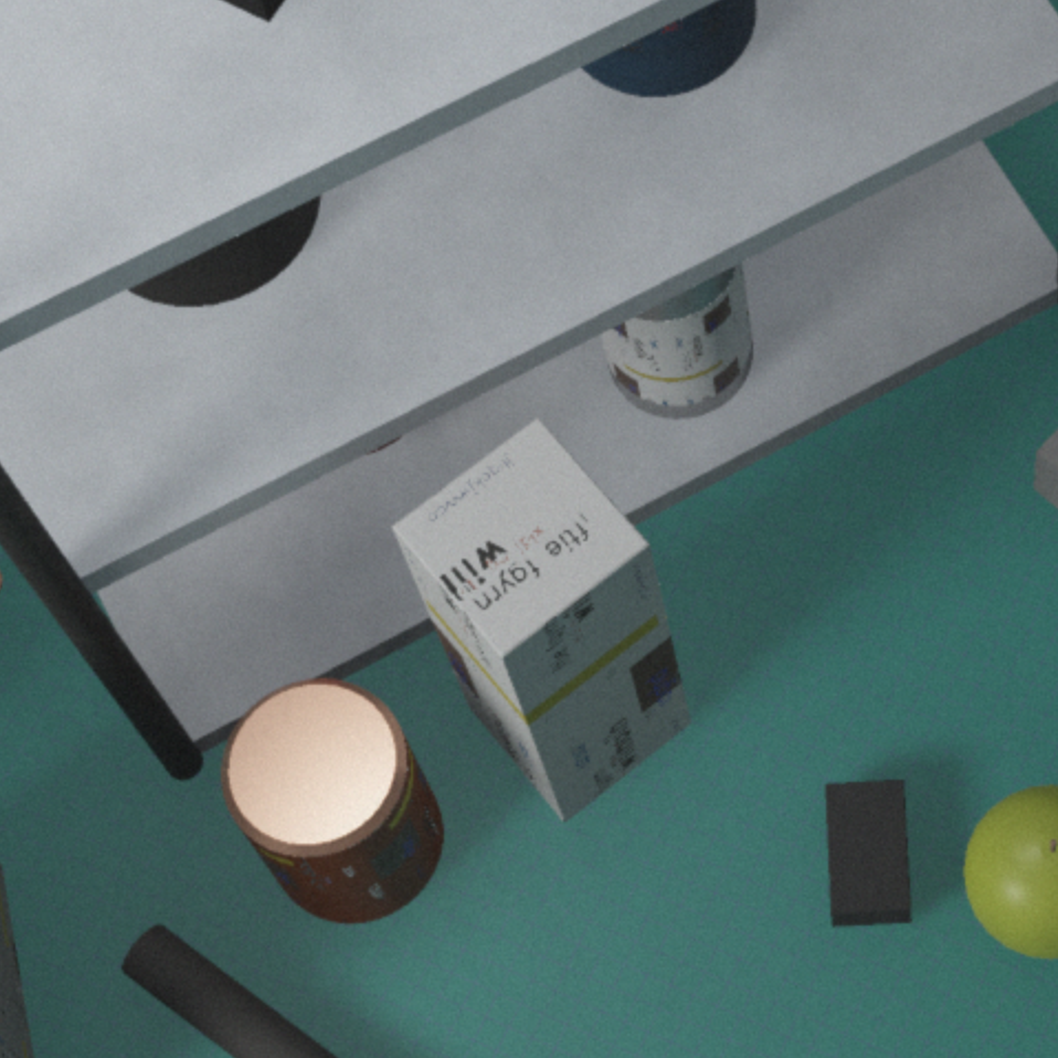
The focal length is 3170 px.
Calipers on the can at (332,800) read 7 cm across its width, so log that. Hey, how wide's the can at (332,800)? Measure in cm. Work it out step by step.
Actual size = 7.0 cm (from the question)
There's nothing to calculate: the width is 7.0 cm.
